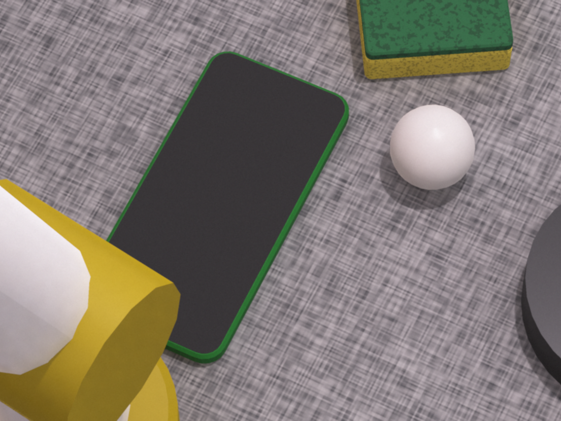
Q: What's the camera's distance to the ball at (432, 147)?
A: 1092 millimetres from the camera.
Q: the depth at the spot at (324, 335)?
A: 1089 millimetres or so.
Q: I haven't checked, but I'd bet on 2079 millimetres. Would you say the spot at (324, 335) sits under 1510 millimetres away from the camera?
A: yes
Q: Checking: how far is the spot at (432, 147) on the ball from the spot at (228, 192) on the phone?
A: 99 millimetres
